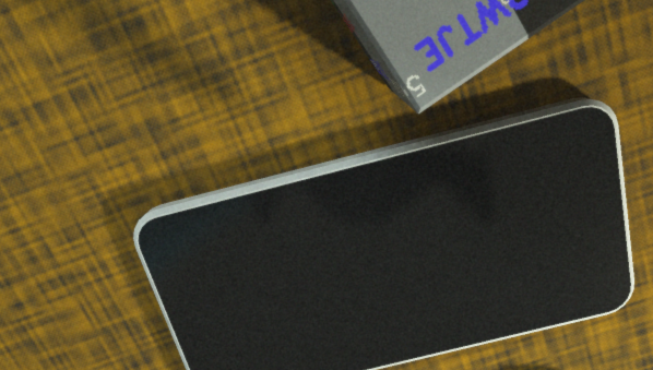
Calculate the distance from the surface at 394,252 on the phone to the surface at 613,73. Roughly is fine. About 8 cm
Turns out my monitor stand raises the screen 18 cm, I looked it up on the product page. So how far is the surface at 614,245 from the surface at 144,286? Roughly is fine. About 14 cm
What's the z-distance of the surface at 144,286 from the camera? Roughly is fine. About 16 cm
